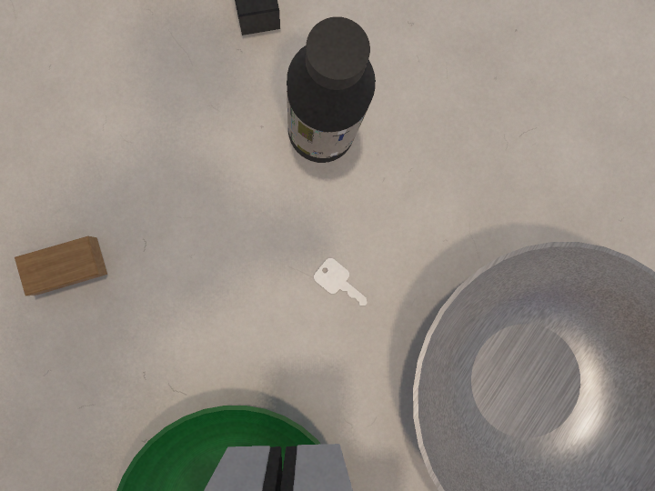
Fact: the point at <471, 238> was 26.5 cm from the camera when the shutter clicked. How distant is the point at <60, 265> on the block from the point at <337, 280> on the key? 13.2 cm
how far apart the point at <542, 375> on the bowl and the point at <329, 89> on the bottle 18.4 cm
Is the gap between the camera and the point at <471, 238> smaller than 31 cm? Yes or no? Yes
